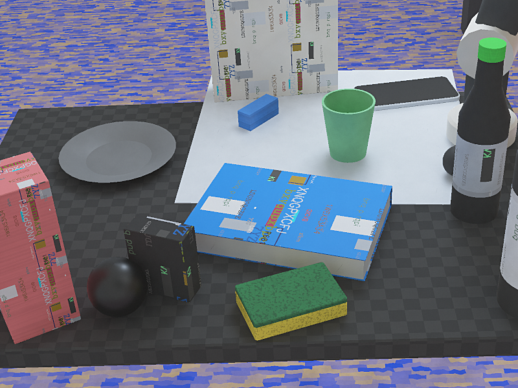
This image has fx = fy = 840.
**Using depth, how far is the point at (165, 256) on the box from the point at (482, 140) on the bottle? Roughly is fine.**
about 39 centimetres

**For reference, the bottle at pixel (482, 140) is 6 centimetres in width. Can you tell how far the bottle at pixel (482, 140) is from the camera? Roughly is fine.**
about 101 centimetres

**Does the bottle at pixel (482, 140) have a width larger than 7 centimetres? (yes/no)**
no

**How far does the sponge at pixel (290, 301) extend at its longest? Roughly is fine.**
about 11 centimetres

